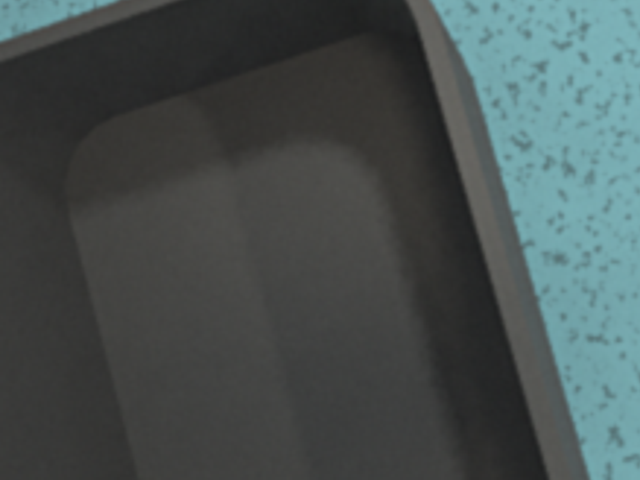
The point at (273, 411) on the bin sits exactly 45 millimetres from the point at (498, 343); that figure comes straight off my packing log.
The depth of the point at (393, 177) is 182 millimetres.
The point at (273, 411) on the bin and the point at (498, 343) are 45 millimetres apart.
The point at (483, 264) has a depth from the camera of 176 millimetres.
